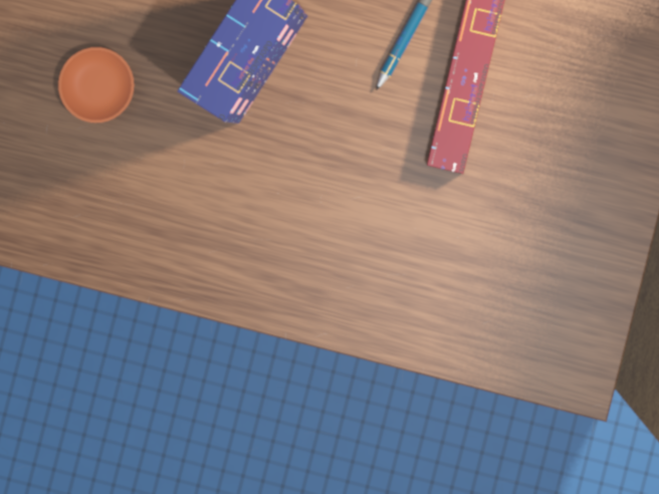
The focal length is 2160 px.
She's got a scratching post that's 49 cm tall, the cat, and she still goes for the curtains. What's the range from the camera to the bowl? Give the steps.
Actual size ≈ 8.8 cm
Opposite edges: (58, 84), (133, 84)
Size in pixels = 133 - 58 = 75 px
Distance = focal length × actual size / size in pixels = 2160 × 8.8 / 75 = 253.4 cm
